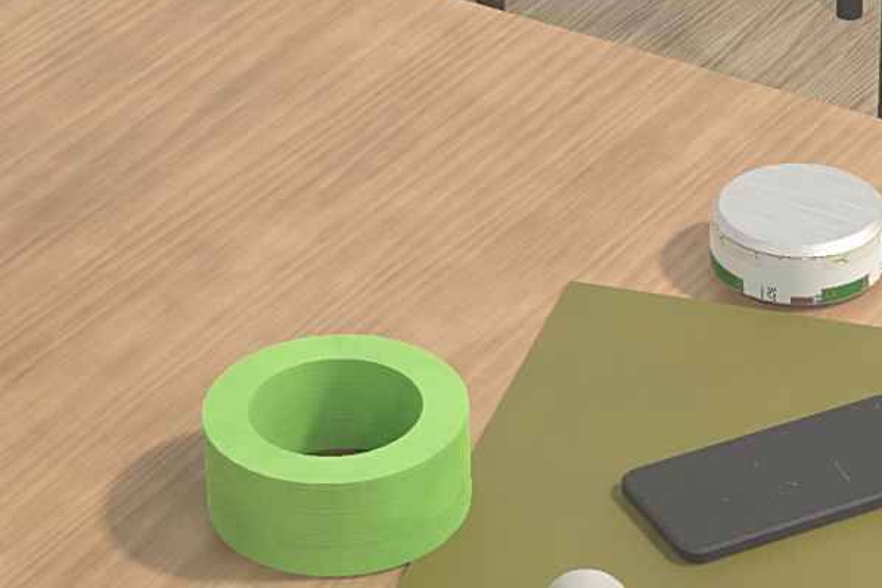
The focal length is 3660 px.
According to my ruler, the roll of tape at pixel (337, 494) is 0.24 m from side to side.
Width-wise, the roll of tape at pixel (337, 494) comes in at 0.24 m.
